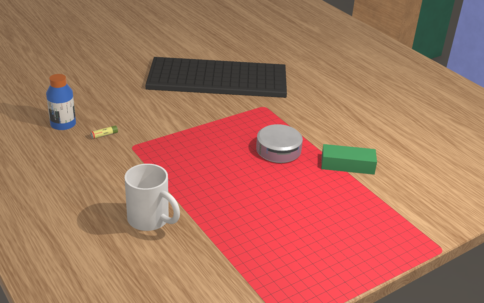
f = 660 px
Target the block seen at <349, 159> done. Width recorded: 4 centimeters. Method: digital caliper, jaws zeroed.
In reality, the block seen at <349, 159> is 4 centimeters wide.
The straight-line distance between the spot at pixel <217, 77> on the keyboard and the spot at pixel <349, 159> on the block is 32.3 centimeters.
